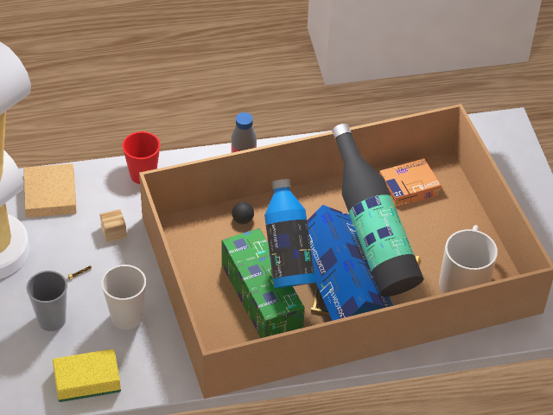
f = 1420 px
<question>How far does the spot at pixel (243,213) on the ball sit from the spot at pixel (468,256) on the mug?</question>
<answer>roughly 0.4 m</answer>
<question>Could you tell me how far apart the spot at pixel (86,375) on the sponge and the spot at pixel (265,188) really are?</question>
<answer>roughly 0.51 m</answer>
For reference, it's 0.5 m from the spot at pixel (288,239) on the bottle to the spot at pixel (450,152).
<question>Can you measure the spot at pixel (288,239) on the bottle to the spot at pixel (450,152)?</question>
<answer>0.5 m</answer>
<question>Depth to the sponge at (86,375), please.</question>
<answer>roughly 2.26 m</answer>
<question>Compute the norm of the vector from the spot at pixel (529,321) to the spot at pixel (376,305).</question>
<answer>roughly 0.28 m</answer>
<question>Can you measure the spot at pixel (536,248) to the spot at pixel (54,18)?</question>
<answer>roughly 2.26 m</answer>
